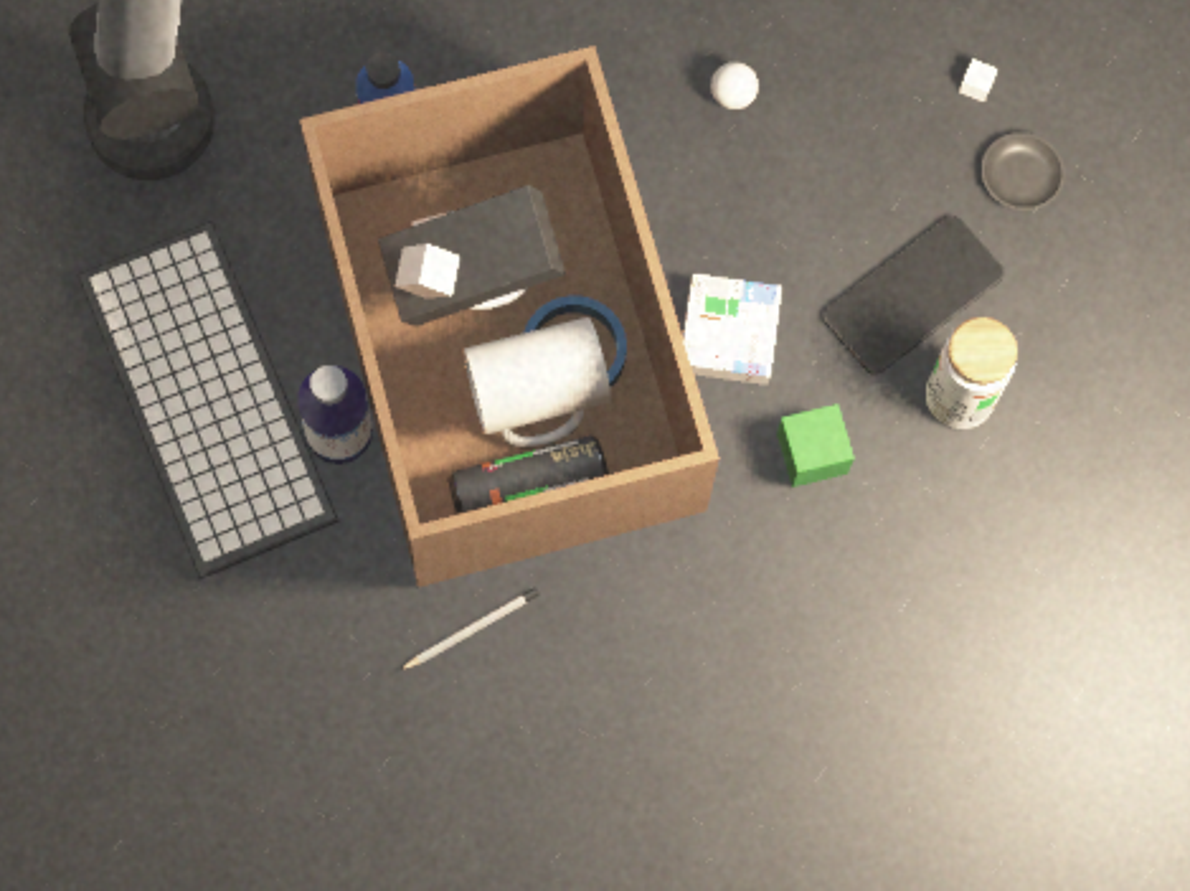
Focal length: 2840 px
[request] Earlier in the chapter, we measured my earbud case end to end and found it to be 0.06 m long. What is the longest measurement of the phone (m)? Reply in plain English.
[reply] I'd put the phone at 0.16 m.
